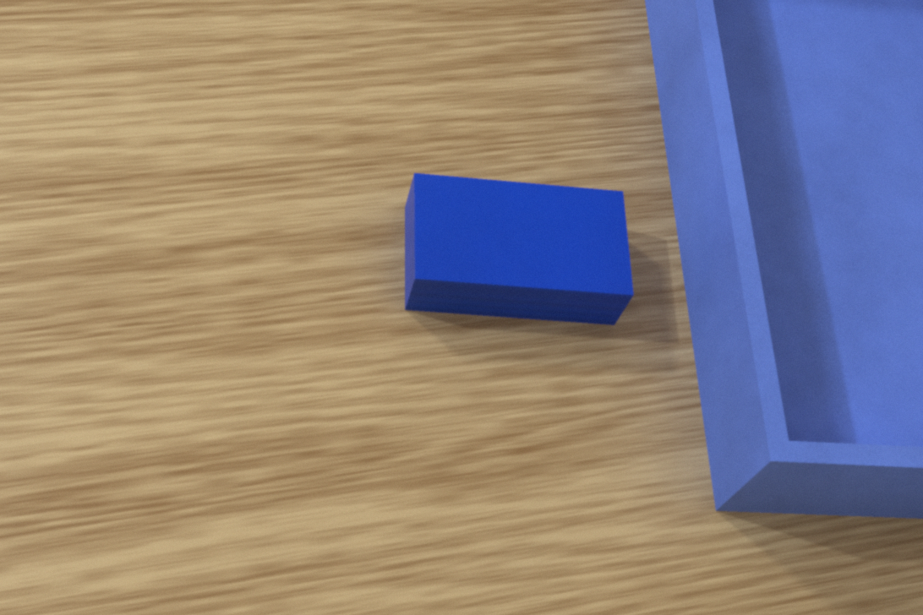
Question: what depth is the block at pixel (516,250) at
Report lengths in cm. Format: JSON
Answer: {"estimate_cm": 41.4}

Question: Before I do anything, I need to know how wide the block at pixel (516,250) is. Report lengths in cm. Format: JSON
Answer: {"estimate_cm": 4.7}

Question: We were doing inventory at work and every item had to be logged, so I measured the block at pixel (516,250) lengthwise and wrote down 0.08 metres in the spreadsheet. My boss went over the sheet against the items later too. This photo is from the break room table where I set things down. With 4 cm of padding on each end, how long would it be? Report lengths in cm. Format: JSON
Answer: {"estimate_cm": 16}

